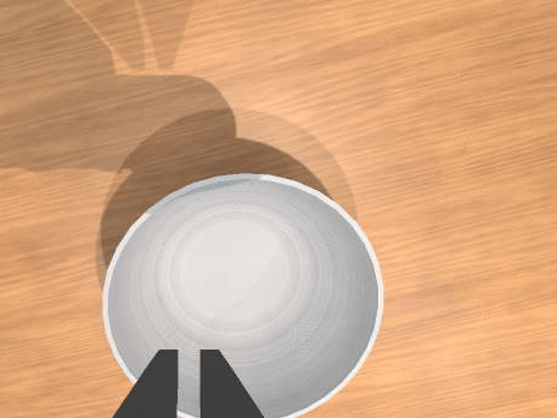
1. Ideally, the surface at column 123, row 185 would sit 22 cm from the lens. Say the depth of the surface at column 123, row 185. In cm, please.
28 cm.
